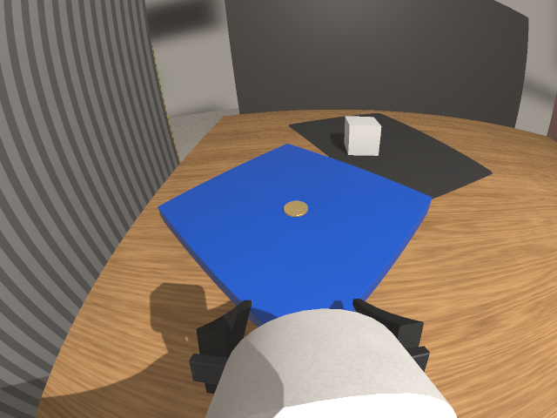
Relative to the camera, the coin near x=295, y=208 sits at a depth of 238mm.
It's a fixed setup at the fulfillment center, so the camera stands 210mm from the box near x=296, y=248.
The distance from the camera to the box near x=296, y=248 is 210mm.
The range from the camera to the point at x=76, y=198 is 366mm.
